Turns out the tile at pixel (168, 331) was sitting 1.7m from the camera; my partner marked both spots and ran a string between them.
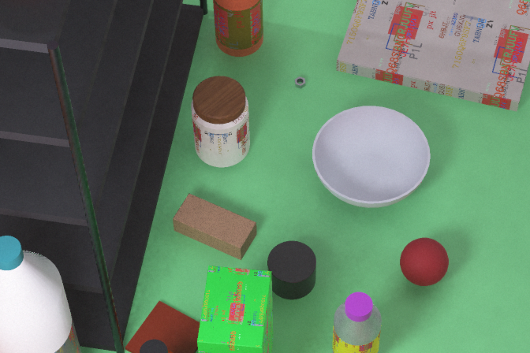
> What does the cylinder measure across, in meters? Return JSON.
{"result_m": 0.05}
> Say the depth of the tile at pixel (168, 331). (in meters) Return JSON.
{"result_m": 1.7}
